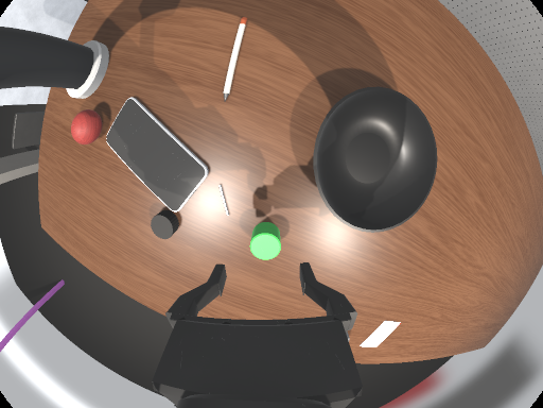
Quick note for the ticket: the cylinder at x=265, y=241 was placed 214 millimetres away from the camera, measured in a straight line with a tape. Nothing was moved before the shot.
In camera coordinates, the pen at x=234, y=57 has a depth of 179 millimetres.
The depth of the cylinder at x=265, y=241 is 214 millimetres.
